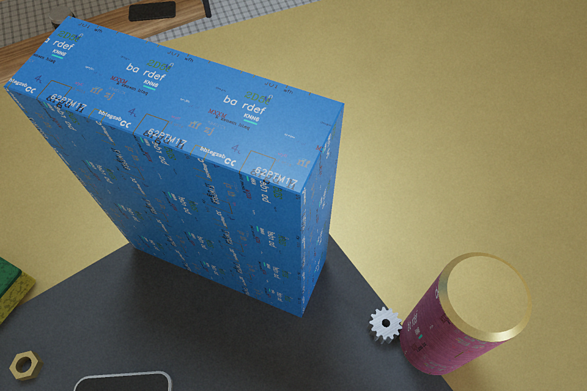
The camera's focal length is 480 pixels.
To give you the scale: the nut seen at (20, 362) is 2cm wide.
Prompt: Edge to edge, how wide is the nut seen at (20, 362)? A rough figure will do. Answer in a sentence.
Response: For the nut seen at (20, 362), the width is 2cm.

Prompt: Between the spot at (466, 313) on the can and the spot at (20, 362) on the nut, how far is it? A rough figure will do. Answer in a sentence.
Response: Between the spot at (20, 362) on the nut and the spot at (466, 313) on the can, the distance is 31cm.

